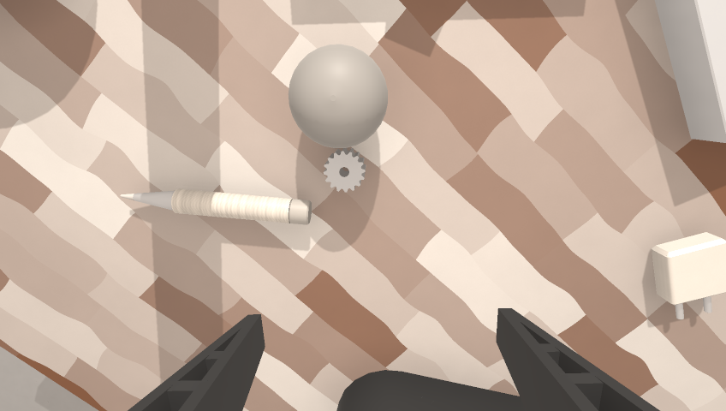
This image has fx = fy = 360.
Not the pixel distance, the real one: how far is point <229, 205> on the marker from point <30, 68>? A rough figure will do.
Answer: 0.16 m
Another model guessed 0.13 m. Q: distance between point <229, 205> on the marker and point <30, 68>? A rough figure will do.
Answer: 0.16 m
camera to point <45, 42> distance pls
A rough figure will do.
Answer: 0.23 m
